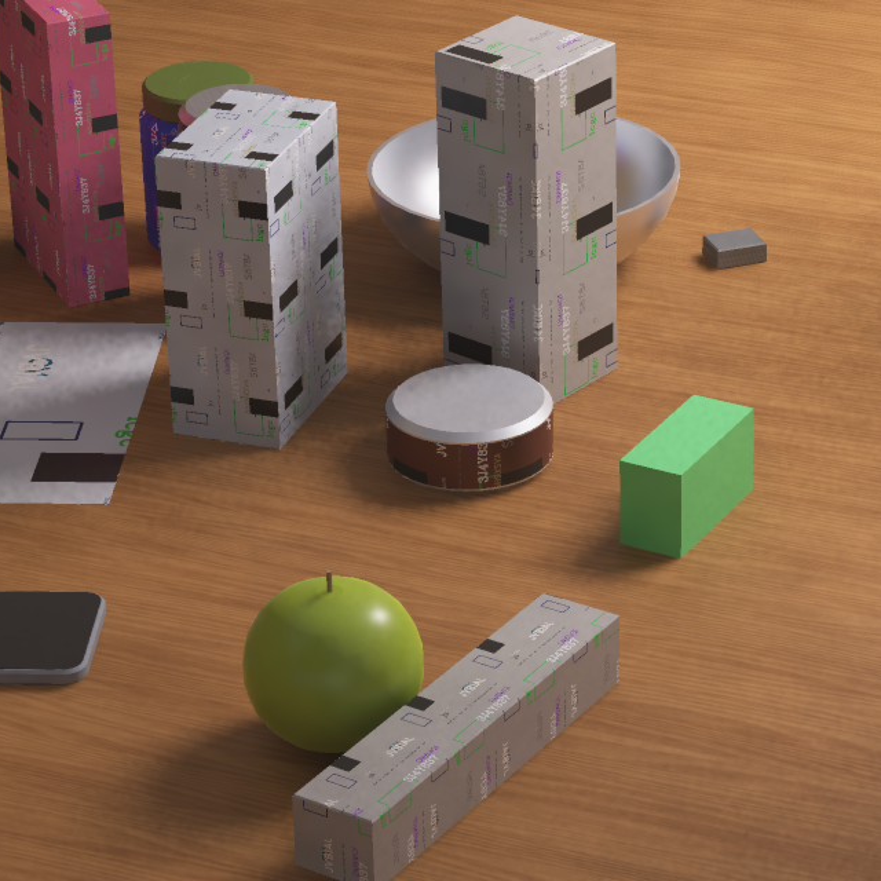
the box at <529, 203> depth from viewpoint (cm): 186
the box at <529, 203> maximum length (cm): 19
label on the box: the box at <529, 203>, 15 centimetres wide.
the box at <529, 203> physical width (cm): 15
